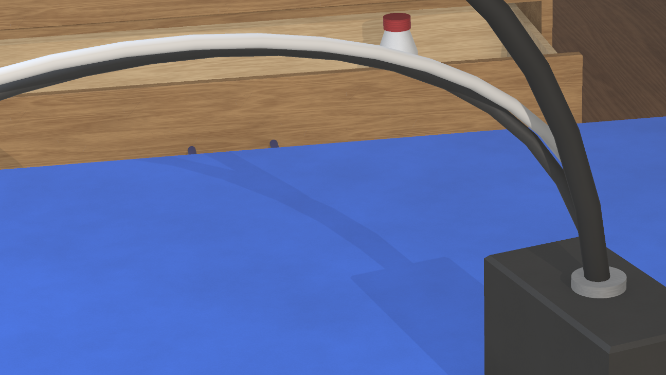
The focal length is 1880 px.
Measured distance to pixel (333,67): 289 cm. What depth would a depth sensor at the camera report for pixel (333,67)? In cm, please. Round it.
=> The camera is 289 cm from pixel (333,67).
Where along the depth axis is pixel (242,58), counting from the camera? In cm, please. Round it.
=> 287 cm from the camera.
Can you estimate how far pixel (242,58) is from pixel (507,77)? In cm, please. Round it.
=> I get 52 cm.
